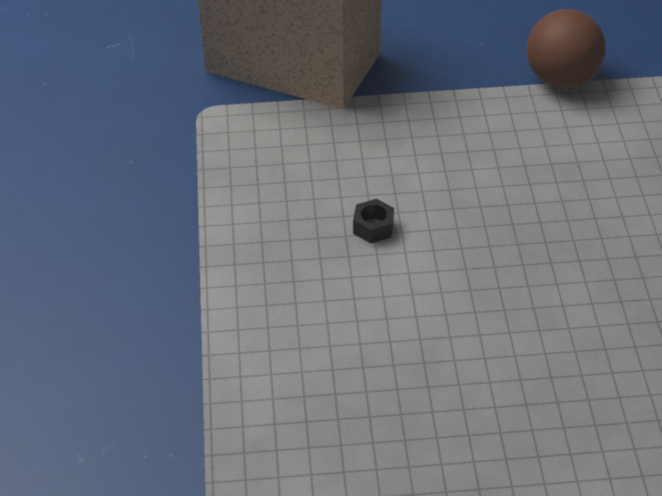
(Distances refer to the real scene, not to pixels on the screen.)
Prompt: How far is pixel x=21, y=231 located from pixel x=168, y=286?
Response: approximately 8.7cm

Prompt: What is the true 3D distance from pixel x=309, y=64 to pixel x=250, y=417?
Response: approximately 21.8cm

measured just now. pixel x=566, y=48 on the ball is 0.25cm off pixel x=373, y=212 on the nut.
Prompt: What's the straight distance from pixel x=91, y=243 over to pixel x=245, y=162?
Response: approximately 9.4cm

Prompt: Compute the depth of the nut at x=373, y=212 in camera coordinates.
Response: approximately 68.1cm

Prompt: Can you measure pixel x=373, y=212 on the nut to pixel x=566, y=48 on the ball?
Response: That 0.25cm doesn't fit this picture. I'd estimate 14.3cm.

